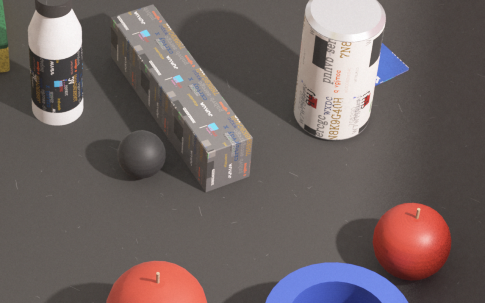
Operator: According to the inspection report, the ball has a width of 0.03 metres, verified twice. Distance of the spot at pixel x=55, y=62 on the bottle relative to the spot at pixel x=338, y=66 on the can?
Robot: 0.18 metres.
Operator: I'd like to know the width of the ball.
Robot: 0.03 metres.
